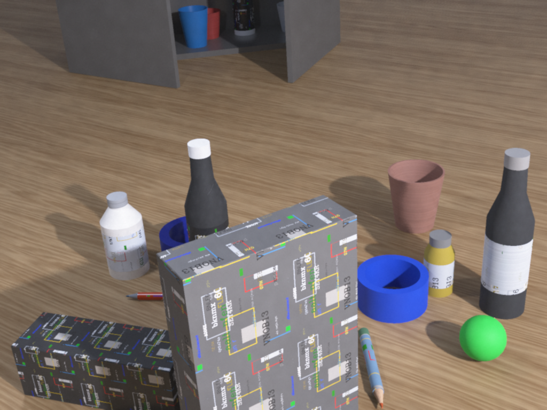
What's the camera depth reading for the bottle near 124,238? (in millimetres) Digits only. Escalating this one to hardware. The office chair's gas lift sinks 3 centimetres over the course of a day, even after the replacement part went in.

1093

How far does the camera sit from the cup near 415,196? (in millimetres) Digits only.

1156

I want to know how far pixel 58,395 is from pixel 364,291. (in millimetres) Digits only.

414

